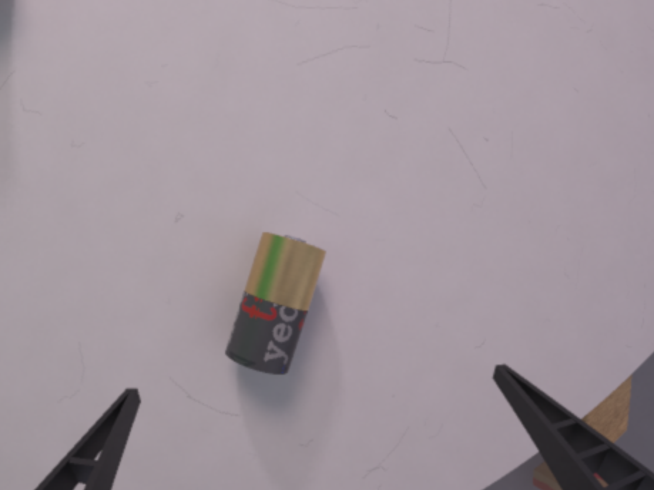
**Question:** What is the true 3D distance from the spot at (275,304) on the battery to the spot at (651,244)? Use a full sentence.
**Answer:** The Euclidean distance from the spot at (275,304) on the battery to the spot at (651,244) measures 325 mm.

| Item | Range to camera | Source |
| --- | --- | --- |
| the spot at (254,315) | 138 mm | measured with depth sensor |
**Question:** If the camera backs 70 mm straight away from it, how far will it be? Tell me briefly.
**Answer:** It works out to 208 mm.

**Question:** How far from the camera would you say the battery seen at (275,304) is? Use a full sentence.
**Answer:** The camera sees the battery seen at (275,304) at a depth of 138 mm.

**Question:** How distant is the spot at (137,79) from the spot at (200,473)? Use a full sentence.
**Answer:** Measured point to point, the spot at (200,473) and the spot at (137,79) are 161 mm apart.

